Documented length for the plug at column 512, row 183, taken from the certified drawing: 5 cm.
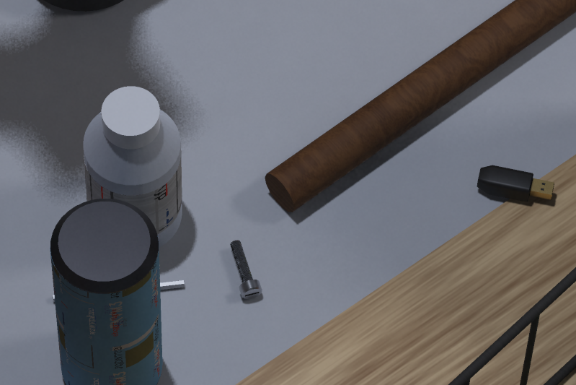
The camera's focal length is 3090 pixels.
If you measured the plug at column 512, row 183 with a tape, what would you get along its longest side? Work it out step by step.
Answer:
Actual span = 5.0 cm, as given
So the length is 5.0 cm.
